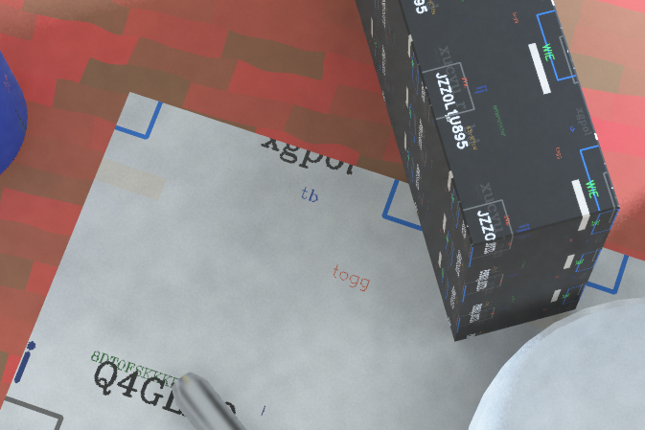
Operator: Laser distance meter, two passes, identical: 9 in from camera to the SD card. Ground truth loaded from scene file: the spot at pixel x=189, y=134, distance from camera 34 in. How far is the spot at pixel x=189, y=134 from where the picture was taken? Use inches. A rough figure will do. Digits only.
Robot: 34
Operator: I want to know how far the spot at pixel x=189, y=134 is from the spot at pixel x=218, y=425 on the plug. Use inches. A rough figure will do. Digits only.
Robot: 6
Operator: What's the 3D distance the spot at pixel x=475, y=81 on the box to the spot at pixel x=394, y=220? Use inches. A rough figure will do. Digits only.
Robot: 7
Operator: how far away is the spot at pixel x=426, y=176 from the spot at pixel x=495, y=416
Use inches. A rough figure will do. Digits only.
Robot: 4
